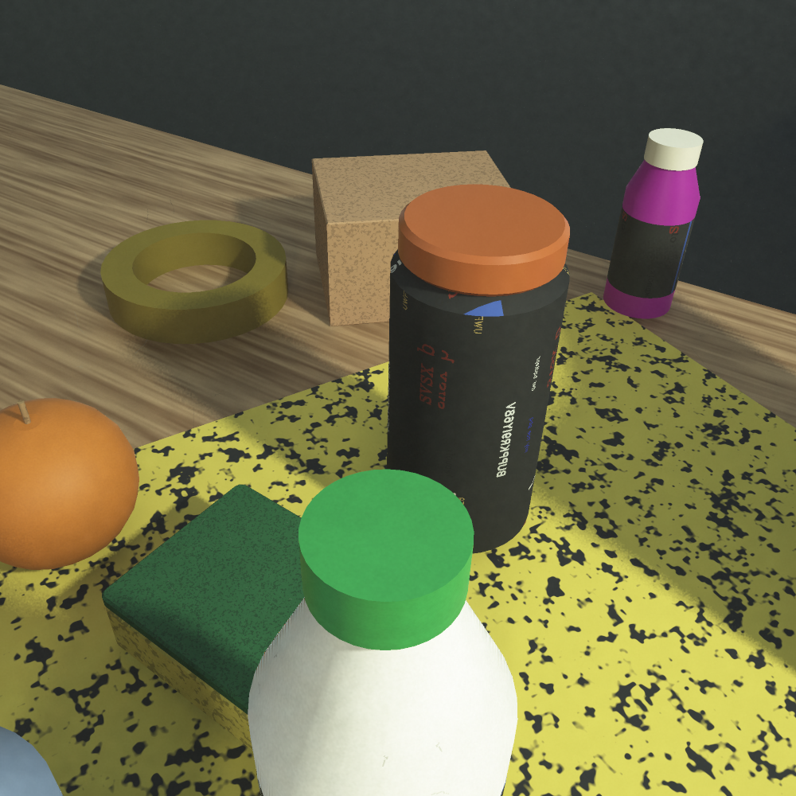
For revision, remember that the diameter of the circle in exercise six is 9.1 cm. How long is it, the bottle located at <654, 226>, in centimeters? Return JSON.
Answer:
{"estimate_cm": 11.3}
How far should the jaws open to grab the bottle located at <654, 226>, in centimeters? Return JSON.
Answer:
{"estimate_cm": 4.2}
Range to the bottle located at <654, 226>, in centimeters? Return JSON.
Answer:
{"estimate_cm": 46.8}
